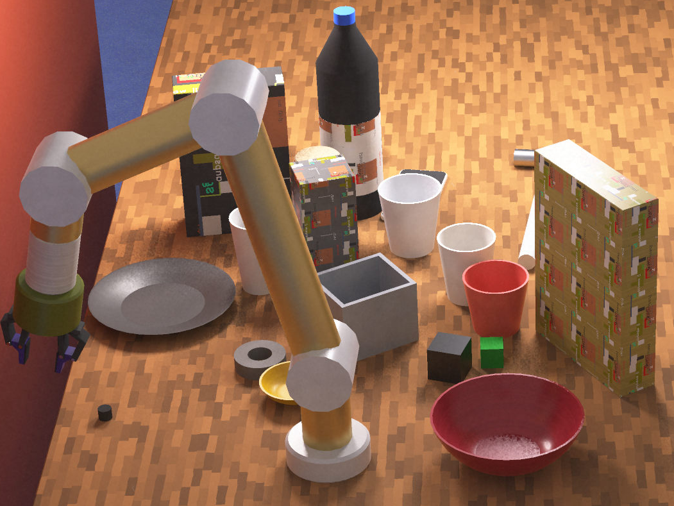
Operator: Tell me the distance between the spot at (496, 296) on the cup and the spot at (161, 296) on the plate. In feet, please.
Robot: Approximately 1.6 ft.
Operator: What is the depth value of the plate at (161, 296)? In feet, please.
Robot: Approximately 10.6 ft.
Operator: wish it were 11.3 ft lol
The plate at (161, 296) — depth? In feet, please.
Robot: Approximately 10.6 ft.
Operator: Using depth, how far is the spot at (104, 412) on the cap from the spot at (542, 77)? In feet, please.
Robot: Approximately 3.7 ft.
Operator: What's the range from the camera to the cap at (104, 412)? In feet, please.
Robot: Approximately 9.7 ft.
